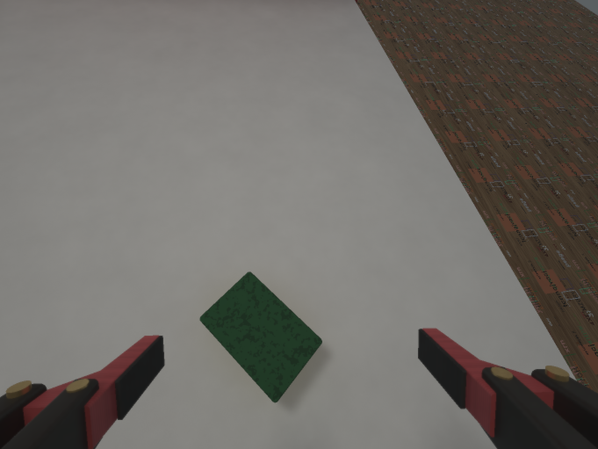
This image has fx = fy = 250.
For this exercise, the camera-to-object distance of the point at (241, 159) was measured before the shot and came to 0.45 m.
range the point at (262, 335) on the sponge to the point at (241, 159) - 0.3 m
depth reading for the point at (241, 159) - 0.45 m
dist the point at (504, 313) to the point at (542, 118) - 3.49 m
